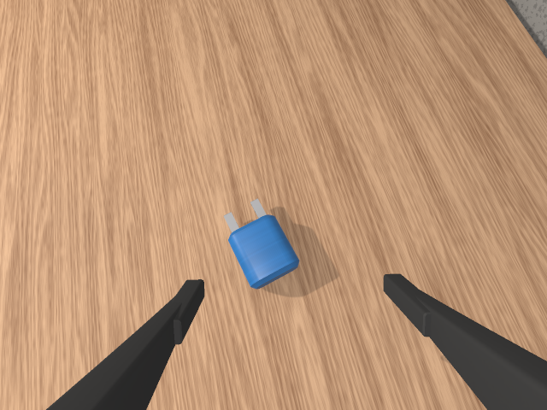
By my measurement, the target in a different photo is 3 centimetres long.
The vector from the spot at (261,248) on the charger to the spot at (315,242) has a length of 4 centimetres.
